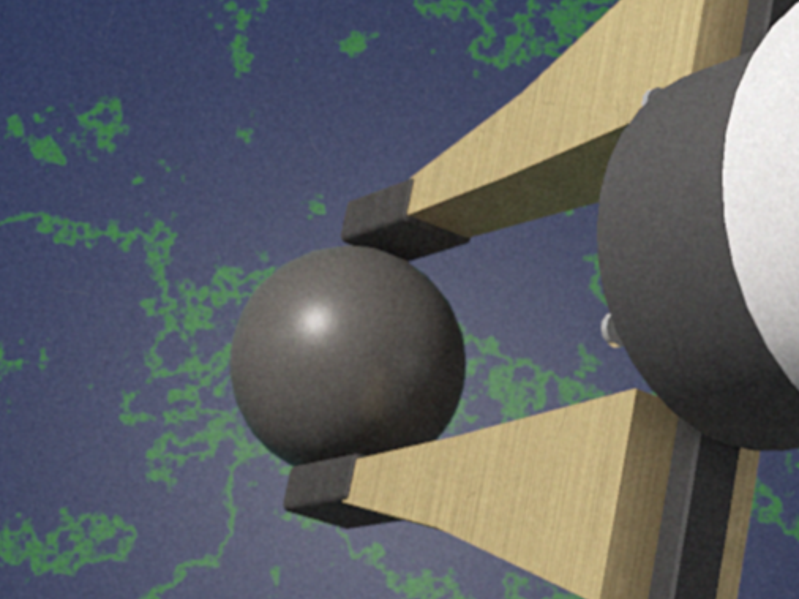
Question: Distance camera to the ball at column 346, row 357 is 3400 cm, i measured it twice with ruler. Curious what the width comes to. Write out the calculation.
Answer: 3400 cm can't be right, so I'll go by the picture.
Distance ≈ 45.0 cm
Edges: (231, 371), (462, 333)
Size in pixels = sqrt((462 - 231)^2 + (371 - 333)^2) = 234 px
Focal length ≈ 2520 px
Physical size = distance * size in pixels / focal length = 45.0 * 234 / 2520 = 4.2 cm
